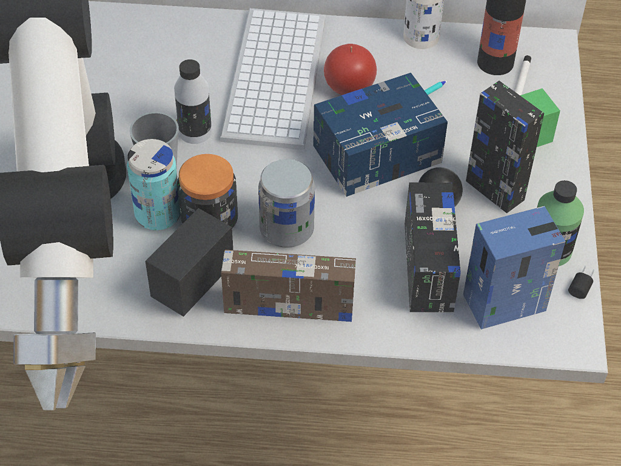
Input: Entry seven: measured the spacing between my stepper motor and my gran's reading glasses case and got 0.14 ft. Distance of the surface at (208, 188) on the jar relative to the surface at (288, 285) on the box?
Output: My estimate is 0.6 ft.
